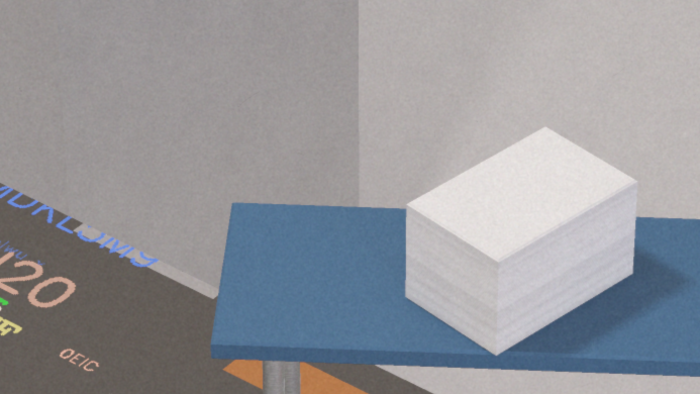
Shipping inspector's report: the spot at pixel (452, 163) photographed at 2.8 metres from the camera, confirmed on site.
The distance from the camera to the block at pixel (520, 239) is 1.2 metres.
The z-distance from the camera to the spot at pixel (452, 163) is 2.8 metres.
